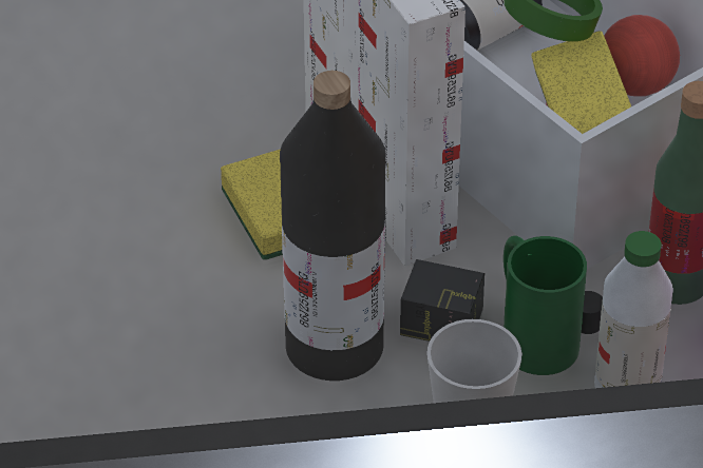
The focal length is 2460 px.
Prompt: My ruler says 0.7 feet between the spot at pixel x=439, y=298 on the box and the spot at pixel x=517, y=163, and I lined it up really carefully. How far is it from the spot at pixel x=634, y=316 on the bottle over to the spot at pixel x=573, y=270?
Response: 0.5 feet

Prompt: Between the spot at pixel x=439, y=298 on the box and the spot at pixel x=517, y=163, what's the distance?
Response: 0.7 feet

